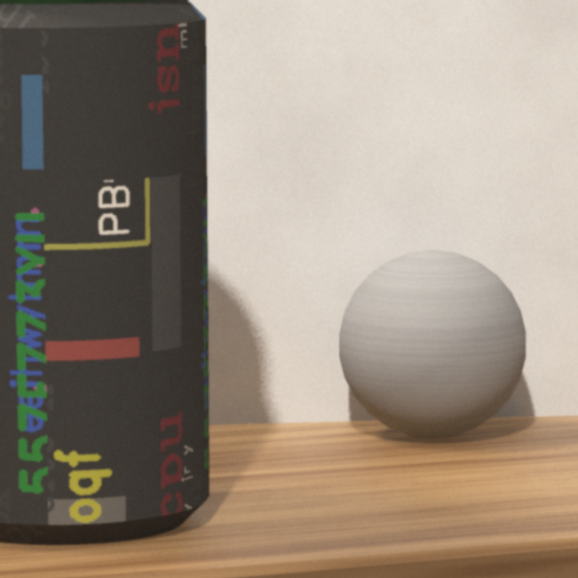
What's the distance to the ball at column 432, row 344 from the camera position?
0.881 m.
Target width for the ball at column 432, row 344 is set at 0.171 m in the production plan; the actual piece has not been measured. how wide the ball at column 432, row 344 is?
0.048 m.
